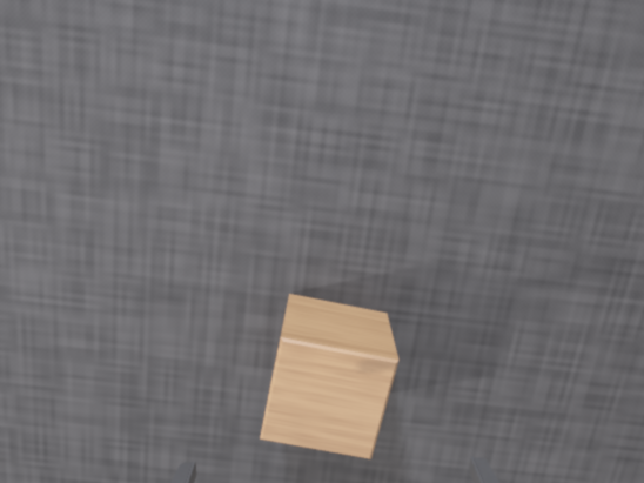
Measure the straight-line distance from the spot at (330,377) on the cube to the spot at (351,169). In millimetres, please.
roughly 89 mm
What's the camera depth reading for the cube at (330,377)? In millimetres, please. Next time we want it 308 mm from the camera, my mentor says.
roughly 208 mm
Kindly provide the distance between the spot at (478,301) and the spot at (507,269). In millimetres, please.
roughly 20 mm
